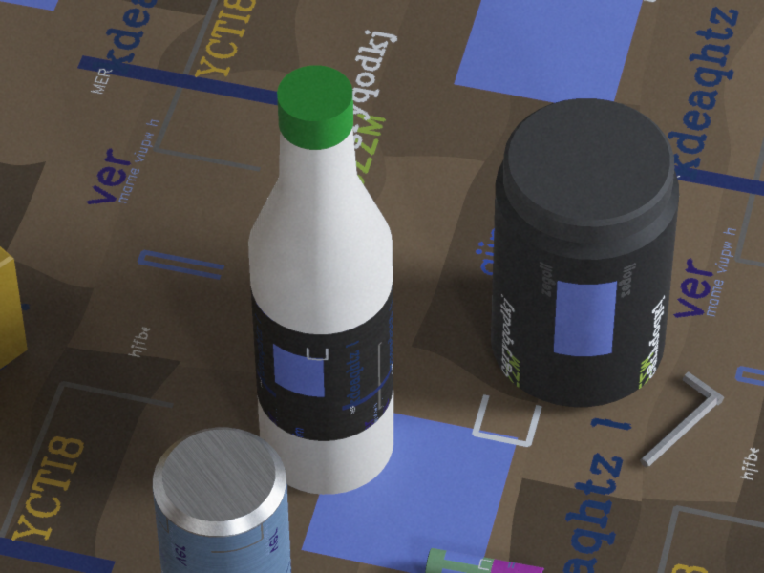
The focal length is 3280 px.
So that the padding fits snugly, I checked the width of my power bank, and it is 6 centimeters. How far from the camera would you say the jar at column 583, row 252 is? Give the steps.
True size ~ 7.8 cm
Endpoints: (494, 249), (672, 255)
Apparent size = sqrt((672 - 494)**2 + (255 - 249)**2) = 178 px
Distance from the camera = focal length * true size / apparent size = 3280 * 7.8 / 178 = 143.7 cm
